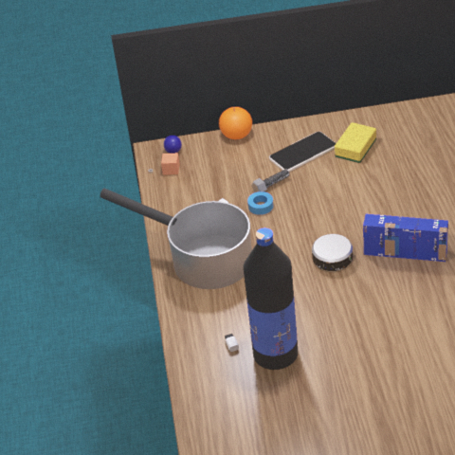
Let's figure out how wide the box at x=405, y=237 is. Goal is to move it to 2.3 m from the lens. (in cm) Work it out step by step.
Depth ≈ 250.7 cm
Endpoints: (403, 257), (406, 217)
Size in pixels = √((406 - 403)² + (257 - 217)²) = 40 px
Focal length ≈ 1210 px
True size = depth · size in pixels / focal length = 250.7 · 40 / 1210 = 8.3 cm
